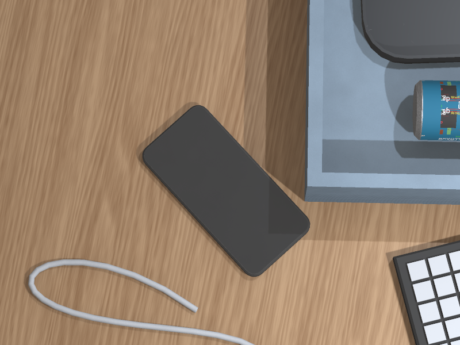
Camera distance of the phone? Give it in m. 1.79 meters
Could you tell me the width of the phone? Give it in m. 0.07 meters
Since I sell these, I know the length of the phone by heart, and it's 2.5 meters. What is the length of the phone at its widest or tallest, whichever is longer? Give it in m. About 0.15 meters, going by the photo. Is 2.5 meters a typo?
